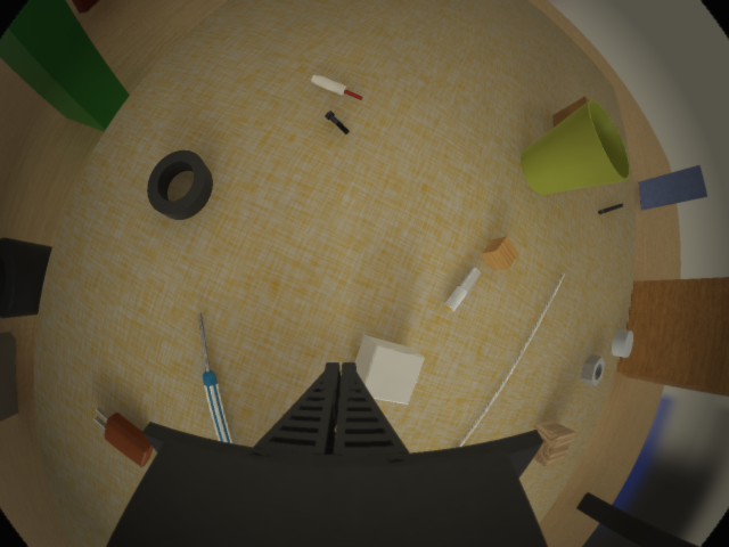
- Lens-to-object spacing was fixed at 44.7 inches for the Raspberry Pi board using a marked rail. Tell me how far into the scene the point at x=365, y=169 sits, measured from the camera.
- 8.3 inches.
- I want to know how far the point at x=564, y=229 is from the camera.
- 10.8 inches.
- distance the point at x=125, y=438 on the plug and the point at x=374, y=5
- 21.2 inches.
